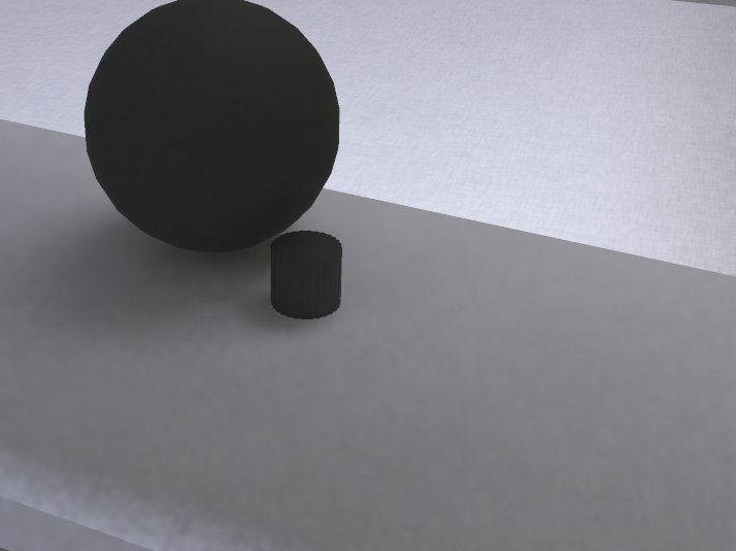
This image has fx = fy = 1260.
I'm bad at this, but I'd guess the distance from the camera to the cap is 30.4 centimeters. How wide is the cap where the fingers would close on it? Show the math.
Distance ~ 30.6 cm
Endpoints: (271, 274), (340, 274)
Size in the image = 340 - 271 = 69 px
True size = distance * size in the image / focal length = 30.6 * 69 / 1260 = 1.7 cm
